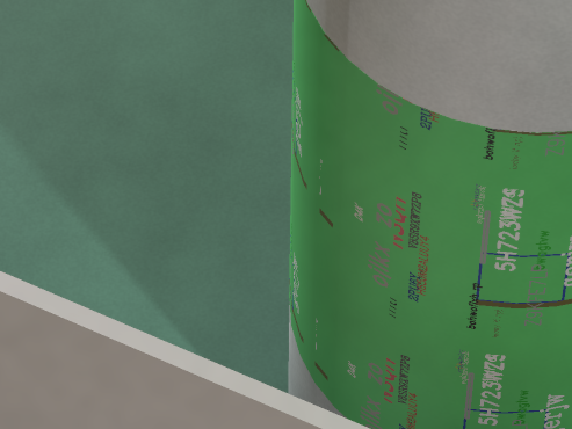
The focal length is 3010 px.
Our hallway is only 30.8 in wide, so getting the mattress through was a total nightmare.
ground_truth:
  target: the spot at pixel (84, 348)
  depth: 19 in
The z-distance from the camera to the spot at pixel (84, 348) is 19 in.
